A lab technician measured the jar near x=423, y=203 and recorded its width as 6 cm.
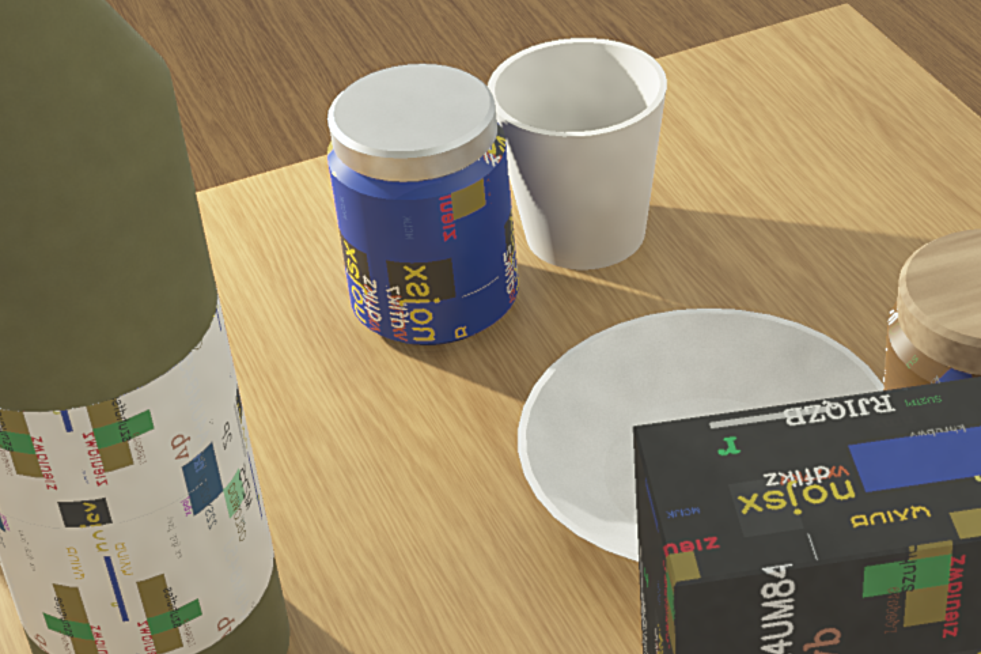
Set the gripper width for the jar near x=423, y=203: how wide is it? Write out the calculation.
Actual span = 6.0 cm (given)
So the width is 6.0 cm.
